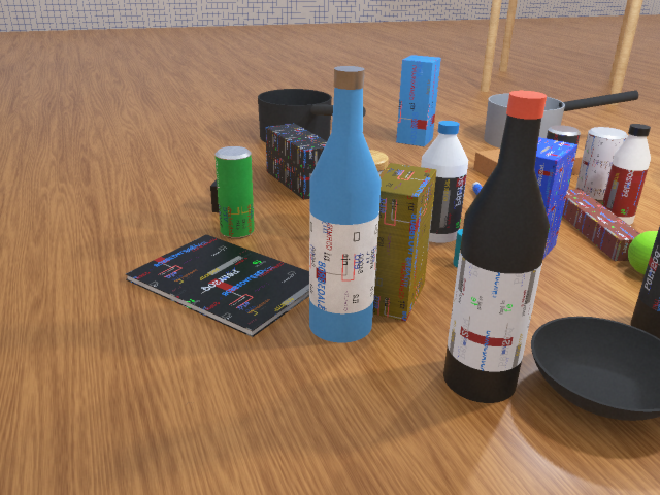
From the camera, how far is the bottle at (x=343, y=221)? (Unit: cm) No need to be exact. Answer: 62 centimetres.
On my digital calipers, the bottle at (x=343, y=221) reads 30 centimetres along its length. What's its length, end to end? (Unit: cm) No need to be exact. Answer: It's 30 centimetres long.
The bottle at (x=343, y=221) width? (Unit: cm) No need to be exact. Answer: 7 centimetres
